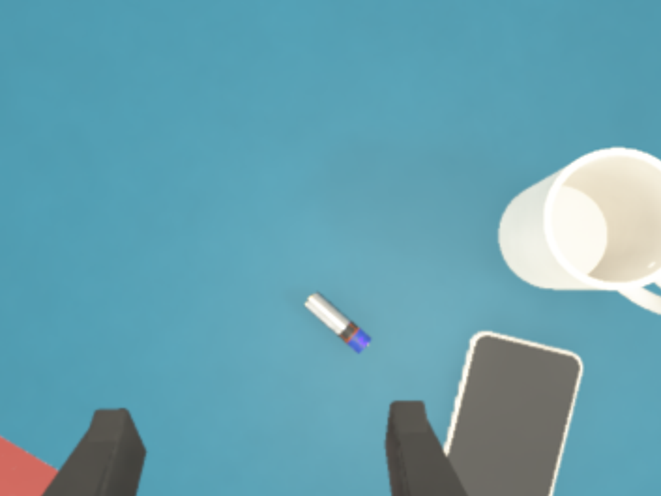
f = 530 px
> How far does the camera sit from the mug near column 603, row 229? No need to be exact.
36 centimetres
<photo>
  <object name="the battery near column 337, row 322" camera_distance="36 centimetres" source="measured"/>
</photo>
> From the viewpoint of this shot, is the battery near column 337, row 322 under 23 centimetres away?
no
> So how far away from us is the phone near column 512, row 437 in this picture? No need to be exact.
35 centimetres
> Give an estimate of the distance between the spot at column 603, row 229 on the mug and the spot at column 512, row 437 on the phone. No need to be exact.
15 centimetres
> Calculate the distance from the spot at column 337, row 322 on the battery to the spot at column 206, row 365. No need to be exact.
10 centimetres
